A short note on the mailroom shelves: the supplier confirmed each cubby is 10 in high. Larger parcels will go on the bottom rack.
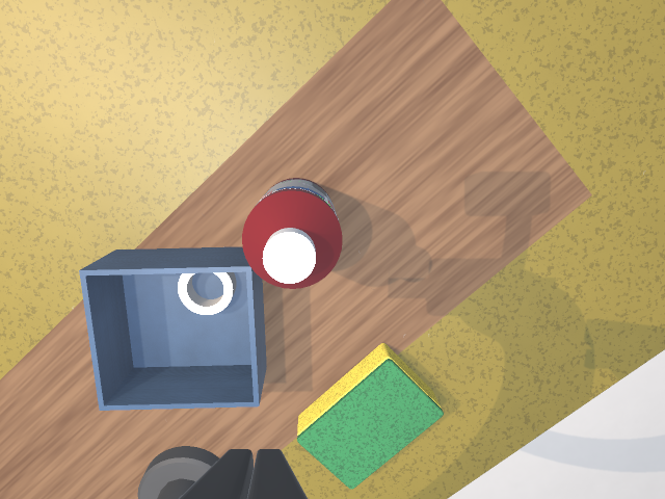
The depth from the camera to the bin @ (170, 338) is 17 in.
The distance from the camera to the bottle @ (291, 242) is 10 in.
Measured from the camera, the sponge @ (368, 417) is 16 in away.
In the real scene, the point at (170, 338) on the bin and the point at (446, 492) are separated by 12 in, point to point.
